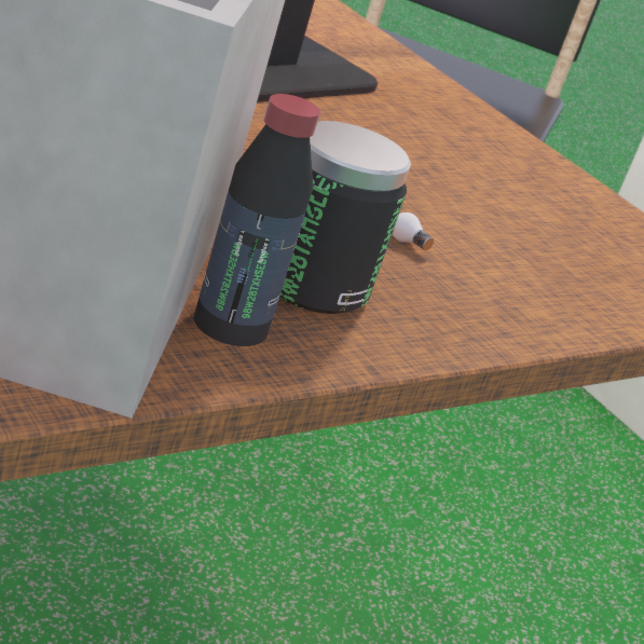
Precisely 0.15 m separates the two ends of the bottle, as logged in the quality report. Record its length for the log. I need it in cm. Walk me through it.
Actual span: about 15.0 cm (as stated)
So the length is 15.0 cm.
